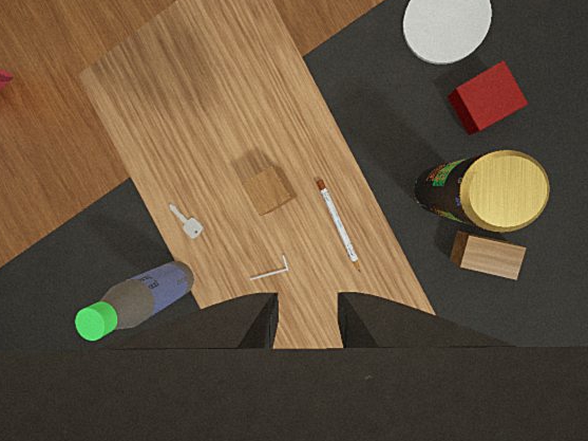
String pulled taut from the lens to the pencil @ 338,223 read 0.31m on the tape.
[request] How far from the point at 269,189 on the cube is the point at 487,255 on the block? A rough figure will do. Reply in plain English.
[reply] Straight-line distance, the point at 487,255 on the block to the point at 269,189 on the cube: 0.24m.
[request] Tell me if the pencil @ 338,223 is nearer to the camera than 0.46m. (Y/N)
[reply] Y
